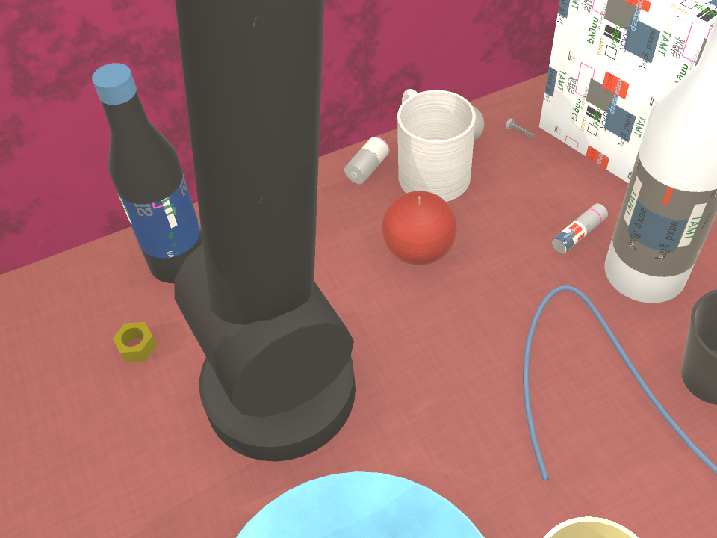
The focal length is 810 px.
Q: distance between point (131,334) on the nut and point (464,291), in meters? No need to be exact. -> 0.32 m
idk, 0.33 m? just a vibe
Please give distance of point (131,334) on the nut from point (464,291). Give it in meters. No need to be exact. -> 0.32 m
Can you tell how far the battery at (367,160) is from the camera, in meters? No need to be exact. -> 0.85 m
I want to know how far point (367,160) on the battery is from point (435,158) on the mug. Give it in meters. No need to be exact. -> 0.09 m
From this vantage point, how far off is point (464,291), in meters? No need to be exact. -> 0.77 m
